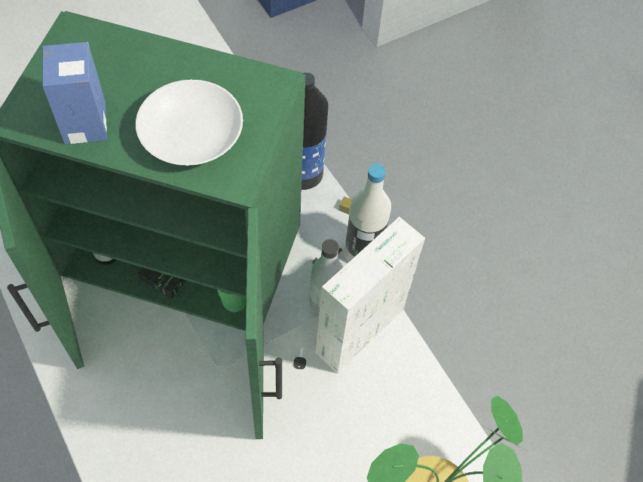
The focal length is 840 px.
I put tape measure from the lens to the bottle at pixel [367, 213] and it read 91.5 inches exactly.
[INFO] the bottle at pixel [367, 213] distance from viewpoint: 91.5 inches.
